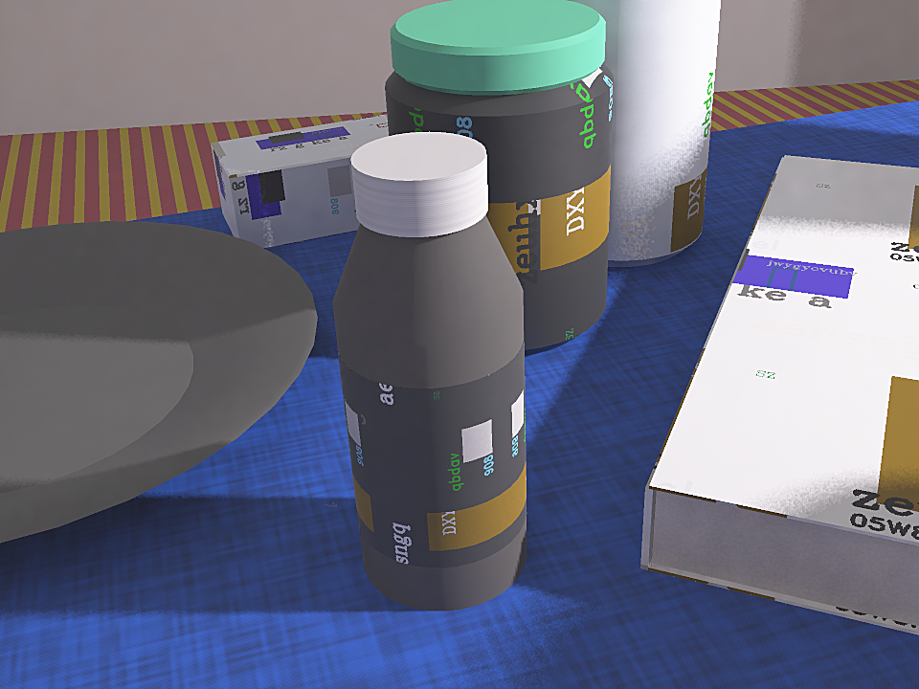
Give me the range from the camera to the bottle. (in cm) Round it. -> about 24cm
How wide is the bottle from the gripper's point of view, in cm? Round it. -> about 4cm
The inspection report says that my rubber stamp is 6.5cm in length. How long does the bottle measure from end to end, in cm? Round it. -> about 12cm
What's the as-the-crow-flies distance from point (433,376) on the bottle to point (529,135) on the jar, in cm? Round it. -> about 12cm
